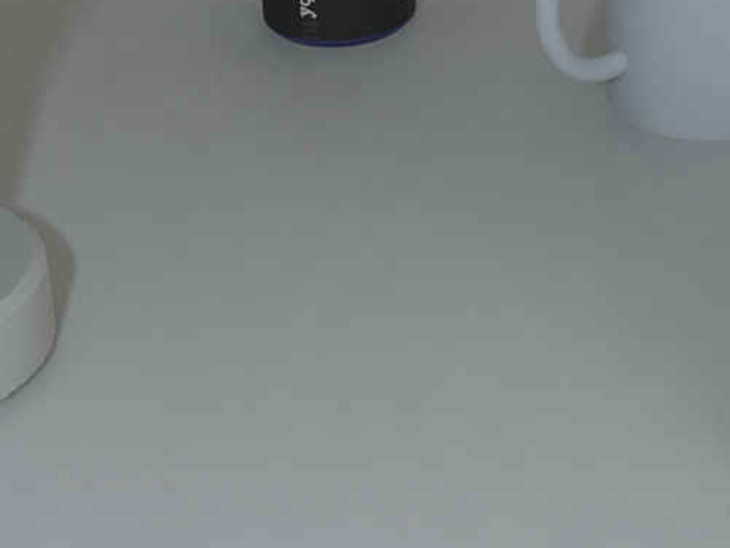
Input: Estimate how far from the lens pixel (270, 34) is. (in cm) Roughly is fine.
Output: 114 cm
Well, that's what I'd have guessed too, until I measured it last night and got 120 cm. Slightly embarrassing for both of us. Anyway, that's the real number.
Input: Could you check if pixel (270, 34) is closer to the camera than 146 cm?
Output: Yes
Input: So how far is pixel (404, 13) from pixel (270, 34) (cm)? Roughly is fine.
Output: 6 cm
